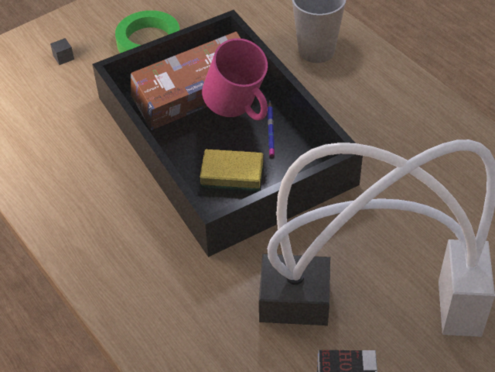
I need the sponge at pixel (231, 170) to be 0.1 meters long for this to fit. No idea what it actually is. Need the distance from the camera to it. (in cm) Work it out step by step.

True size ≈ 9.1 cm
Edges: (201, 168), (262, 172)
Size in pixels = √((262 − 201)² + (172 − 168)²) = 61 px
Focal length ≈ 910 px
Depth = focal length × true size ÷ size in pixels = 910 × 9.1 ÷ 61 = 135.8 cm
